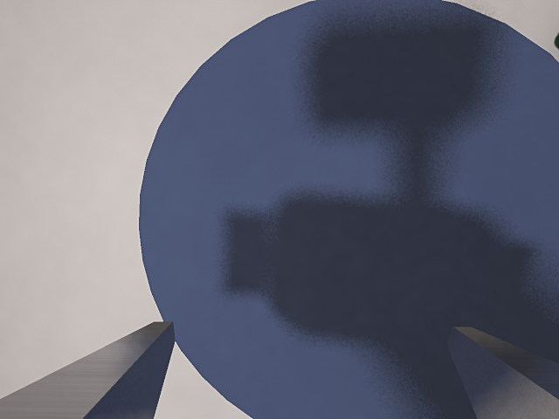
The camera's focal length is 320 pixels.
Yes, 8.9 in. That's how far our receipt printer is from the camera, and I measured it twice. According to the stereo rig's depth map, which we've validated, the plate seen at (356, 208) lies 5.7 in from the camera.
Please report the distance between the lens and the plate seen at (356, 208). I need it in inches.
5.7 in

